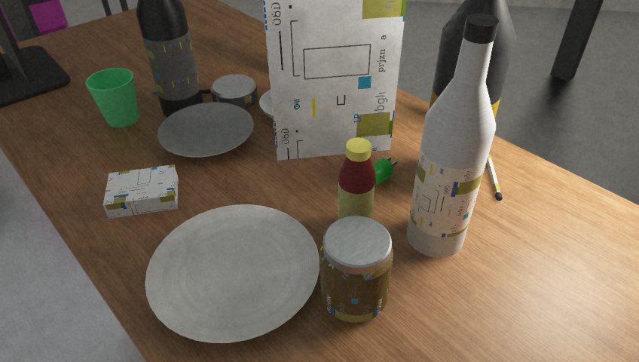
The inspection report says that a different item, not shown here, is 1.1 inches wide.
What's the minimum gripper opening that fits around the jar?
The width across the jar works out to 3 inches.
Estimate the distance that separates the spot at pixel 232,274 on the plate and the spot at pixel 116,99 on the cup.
The 3D distance between the spot at pixel 232,274 on the plate and the spot at pixel 116,99 on the cup comes to 15.8 inches.
